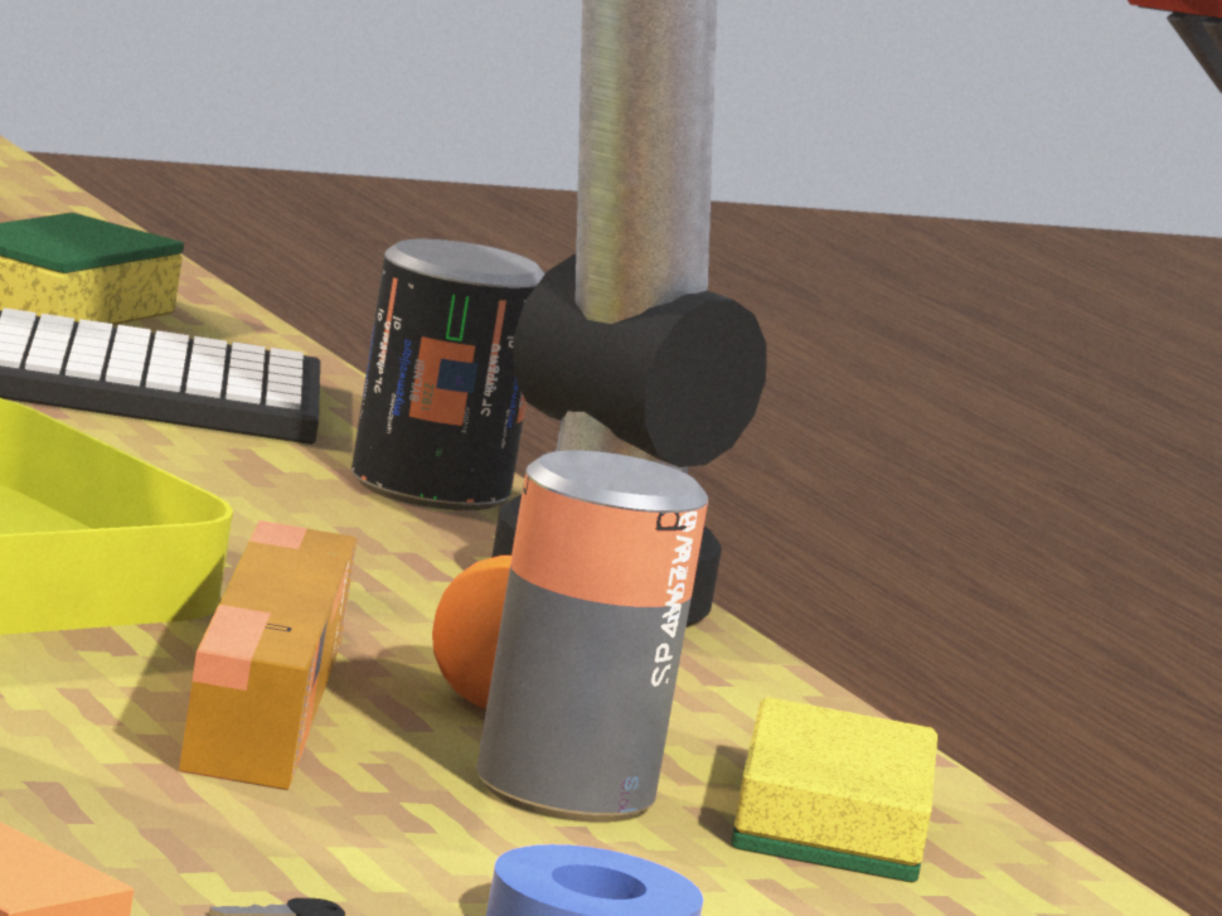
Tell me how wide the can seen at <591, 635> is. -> 0.06 m
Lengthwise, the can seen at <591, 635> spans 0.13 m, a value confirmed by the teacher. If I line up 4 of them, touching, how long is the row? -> 0.52 m
